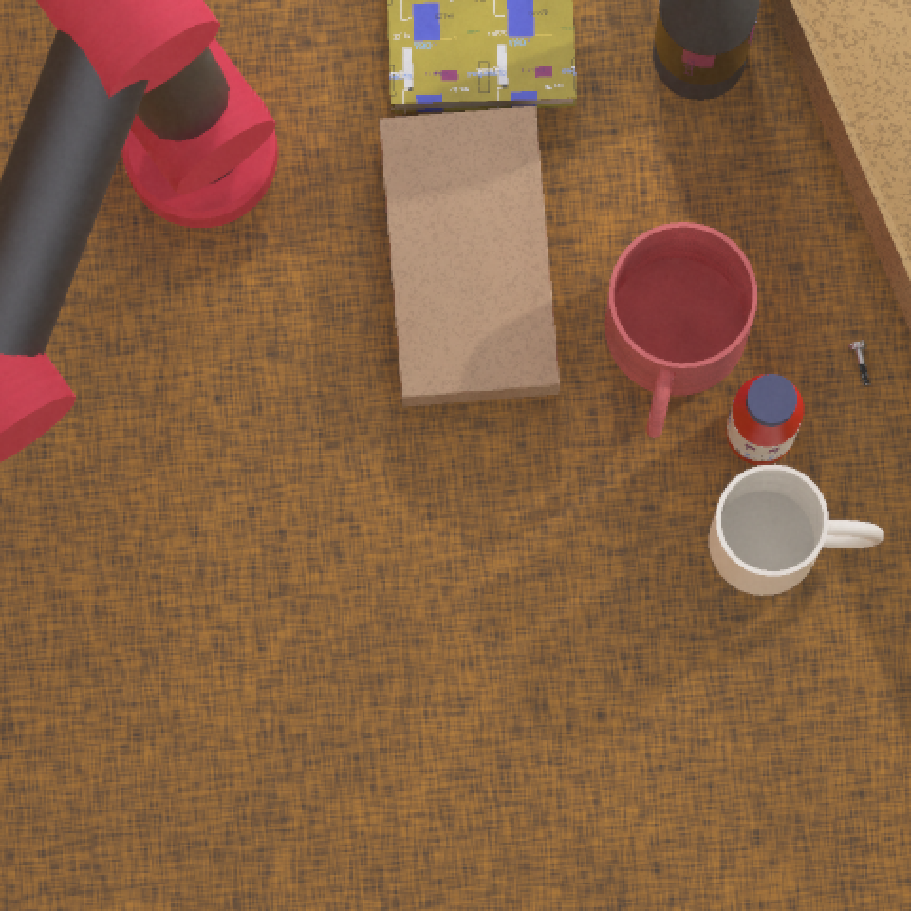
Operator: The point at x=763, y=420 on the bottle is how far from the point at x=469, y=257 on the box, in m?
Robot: 0.23 m.
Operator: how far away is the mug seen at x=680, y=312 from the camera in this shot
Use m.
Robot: 2.85 m.
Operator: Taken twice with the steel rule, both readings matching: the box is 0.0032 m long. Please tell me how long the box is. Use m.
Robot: 0.0032 m can't be right. It looks like about 0.18 m.
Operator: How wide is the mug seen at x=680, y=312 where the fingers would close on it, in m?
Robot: 0.1 m.
